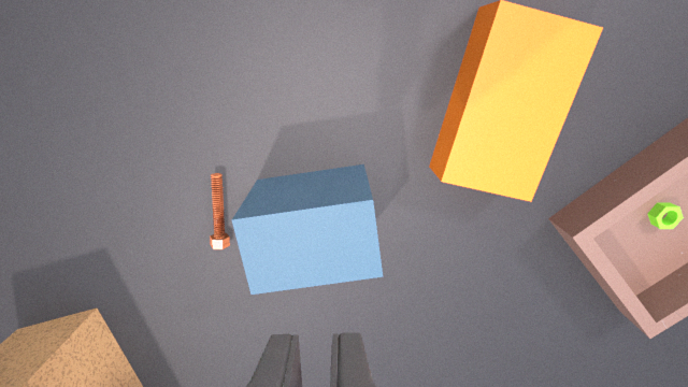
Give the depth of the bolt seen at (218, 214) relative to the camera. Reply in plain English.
The bolt seen at (218, 214) has a depth from the camera of 21.4 cm.
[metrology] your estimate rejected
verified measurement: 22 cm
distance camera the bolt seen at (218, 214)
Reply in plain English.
The depth at the bolt seen at (218, 214) is 22 cm.
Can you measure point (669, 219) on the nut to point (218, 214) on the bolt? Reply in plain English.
A straight line from point (669, 219) on the nut to point (218, 214) on the bolt would be 25.5 cm long.
